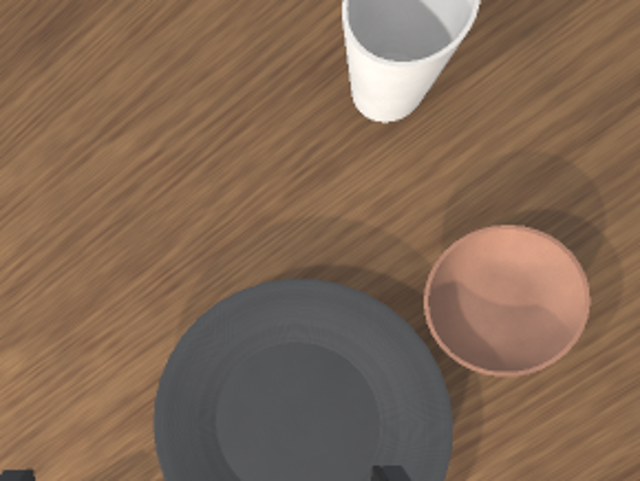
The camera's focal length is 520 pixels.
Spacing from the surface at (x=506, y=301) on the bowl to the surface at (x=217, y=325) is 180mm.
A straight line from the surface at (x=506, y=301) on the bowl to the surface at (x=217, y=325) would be 180mm long.
